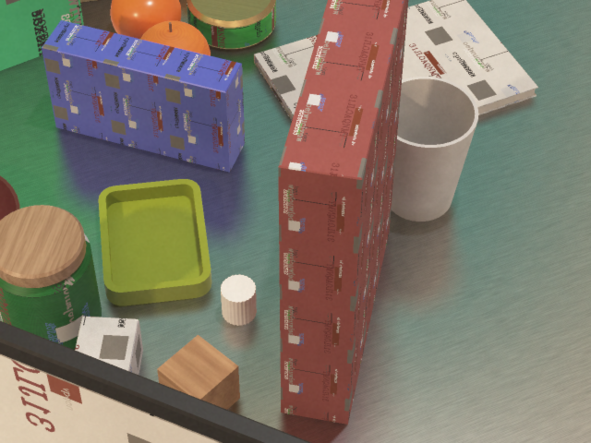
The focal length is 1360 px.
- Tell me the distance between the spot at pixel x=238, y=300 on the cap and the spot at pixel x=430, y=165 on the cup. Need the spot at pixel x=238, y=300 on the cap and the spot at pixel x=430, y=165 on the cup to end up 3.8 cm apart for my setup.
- ~18.7 cm
